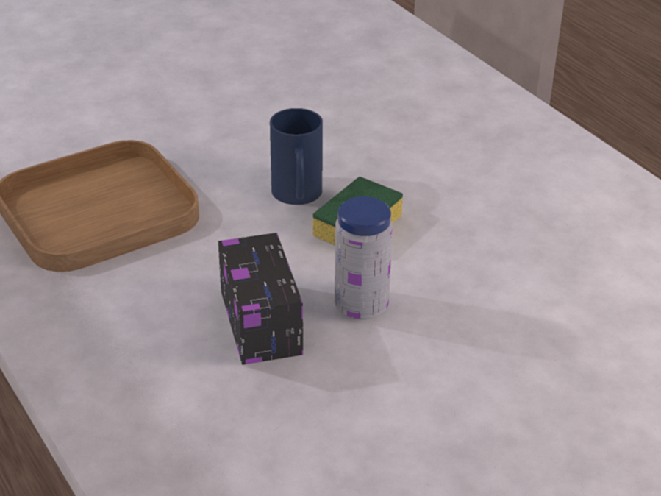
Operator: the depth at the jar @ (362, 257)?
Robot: 133cm
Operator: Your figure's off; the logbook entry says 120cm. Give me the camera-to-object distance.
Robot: 120cm
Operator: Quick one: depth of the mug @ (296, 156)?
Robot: 136cm
